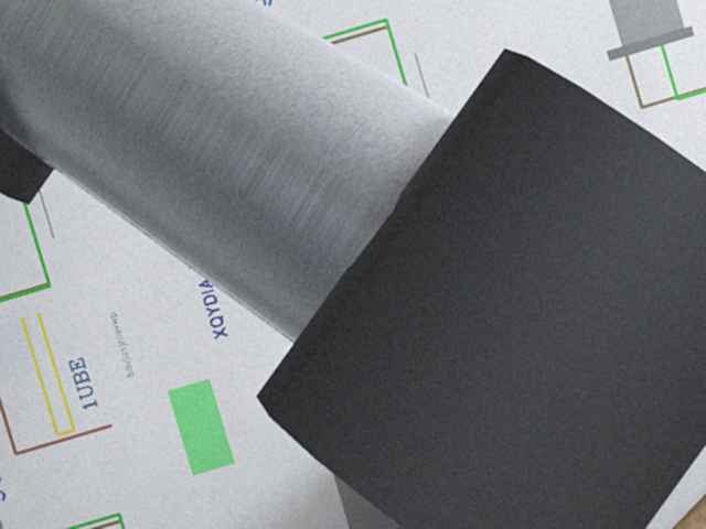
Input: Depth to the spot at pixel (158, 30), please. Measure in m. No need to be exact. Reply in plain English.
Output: Approximately 0.67 m.
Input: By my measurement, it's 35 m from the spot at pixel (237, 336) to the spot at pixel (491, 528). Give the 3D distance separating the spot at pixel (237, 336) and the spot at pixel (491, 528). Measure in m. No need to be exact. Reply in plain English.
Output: I think there's been a mix-up: it looks like 0.46 m, not 35 m.
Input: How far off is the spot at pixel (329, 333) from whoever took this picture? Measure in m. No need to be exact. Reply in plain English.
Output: About 0.57 m.
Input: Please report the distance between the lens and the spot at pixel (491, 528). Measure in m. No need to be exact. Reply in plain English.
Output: It's 0.54 m away.
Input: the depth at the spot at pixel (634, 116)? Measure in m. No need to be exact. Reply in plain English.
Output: The spot at pixel (634, 116) sits about 0.99 m away.
